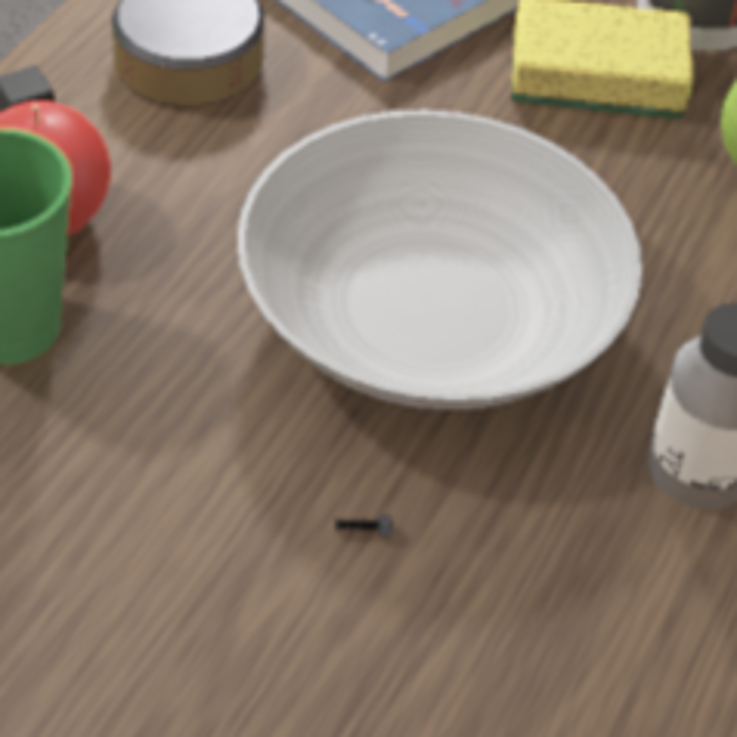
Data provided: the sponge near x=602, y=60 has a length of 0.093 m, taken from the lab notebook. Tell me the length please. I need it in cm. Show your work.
Actual span ≈ 9.3 cm (from the question)
No estimate is needed, so the answer is 9.3 cm.
